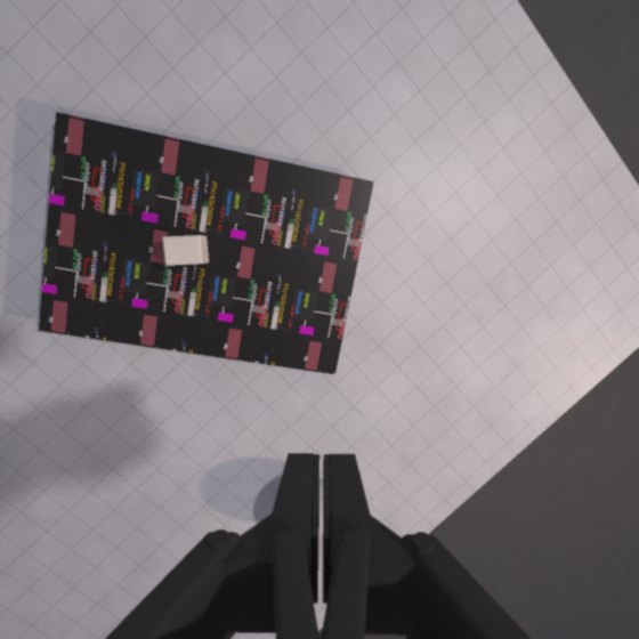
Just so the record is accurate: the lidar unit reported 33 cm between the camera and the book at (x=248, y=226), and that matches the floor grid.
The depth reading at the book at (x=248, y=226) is 33 cm.
